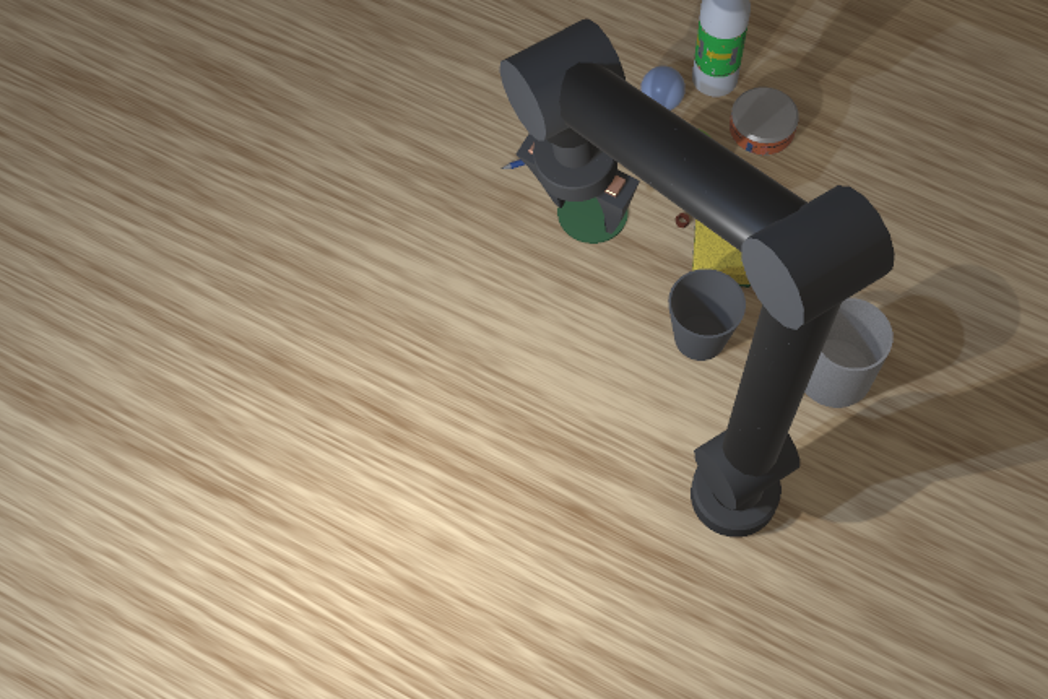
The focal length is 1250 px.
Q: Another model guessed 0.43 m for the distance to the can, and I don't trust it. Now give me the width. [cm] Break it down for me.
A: Depth ≈ 157.4 cm
Edge pixels: (730, 121), (796, 121)
Apparent span = 796 − 730 = 66 px
Real span = depth × apparent span / focal length = 157.4 × 66 / 1250 = 8.3 cm
